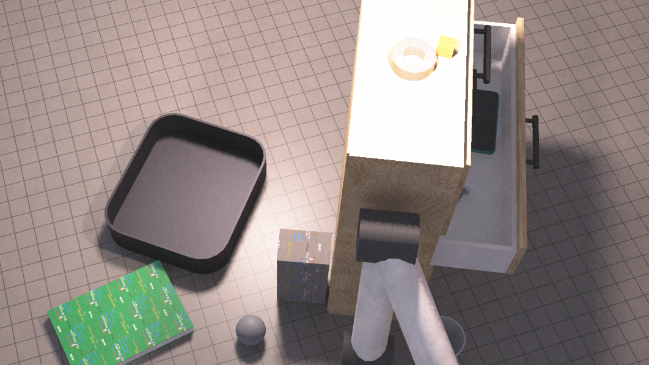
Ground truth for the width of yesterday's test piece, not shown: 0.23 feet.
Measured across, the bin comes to 0.9 feet.
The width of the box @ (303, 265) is 0.3 feet.
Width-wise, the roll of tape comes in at 0.2 feet.
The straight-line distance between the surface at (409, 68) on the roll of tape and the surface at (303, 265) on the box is 1.5 feet.
